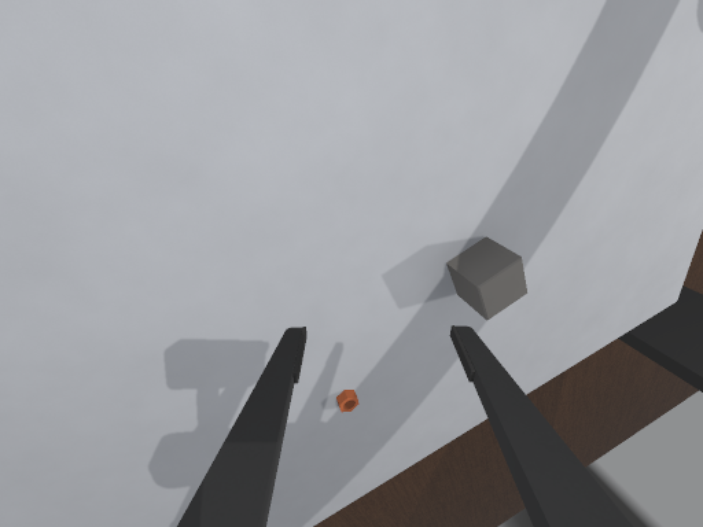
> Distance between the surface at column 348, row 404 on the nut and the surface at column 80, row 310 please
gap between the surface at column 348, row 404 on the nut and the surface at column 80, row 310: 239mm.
239mm.
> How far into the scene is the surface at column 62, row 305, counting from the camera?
203mm.
